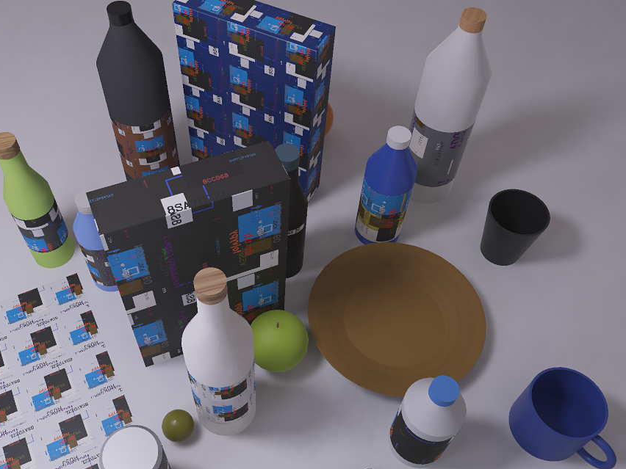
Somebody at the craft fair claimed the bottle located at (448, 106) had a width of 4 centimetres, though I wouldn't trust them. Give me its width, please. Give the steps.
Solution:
Depth ~ 89.1 cm
Opposite edges: (417, 94), (477, 115)
Span in the image = sqrt((477 - 417)**2 + (115 - 94)**2) = 64 px
Focal length ~ 650 px
Physical span = depth * span in the image / focal length = 89.1 * 64 / 650 = 8.8 cm
